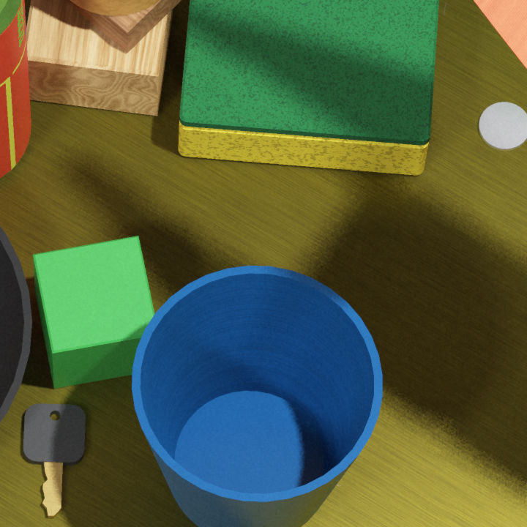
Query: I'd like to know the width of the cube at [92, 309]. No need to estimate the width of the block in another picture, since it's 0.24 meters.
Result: approximately 0.04 meters
